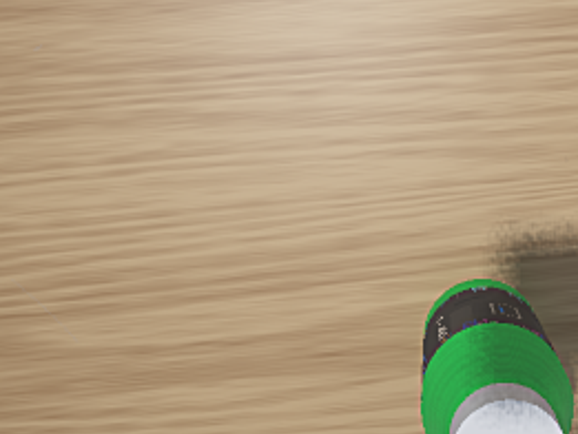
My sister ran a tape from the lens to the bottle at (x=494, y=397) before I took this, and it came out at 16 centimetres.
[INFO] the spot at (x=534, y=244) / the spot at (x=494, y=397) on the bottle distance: 9.1 centimetres.
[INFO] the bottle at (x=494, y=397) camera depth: 16 centimetres.
